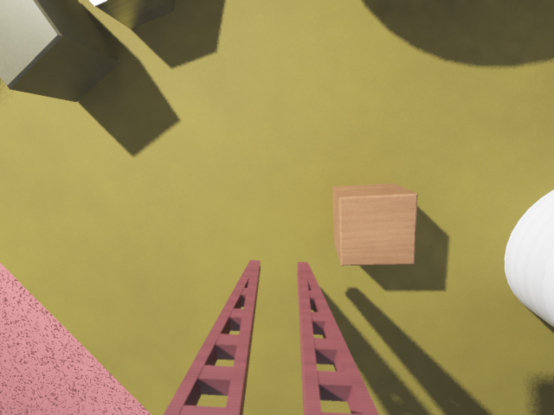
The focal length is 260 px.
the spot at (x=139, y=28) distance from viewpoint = 11.6 centimetres
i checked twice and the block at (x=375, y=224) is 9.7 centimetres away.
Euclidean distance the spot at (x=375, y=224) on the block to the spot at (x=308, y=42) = 8.2 centimetres
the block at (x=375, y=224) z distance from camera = 9.7 centimetres
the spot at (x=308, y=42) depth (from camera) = 11 centimetres
